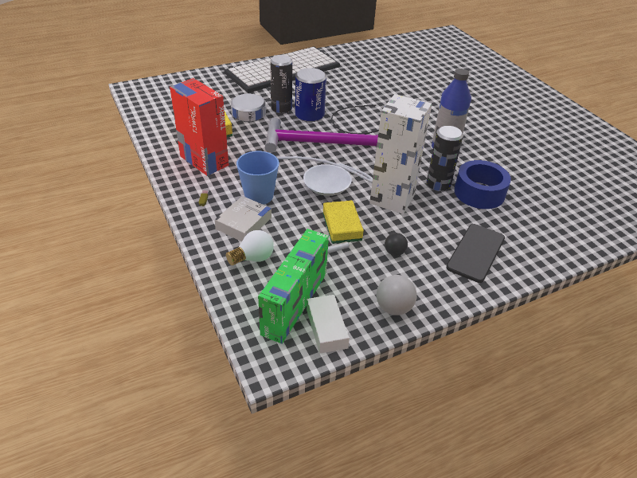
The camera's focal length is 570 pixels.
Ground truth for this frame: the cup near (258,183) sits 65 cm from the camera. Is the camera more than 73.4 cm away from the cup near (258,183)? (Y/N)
N
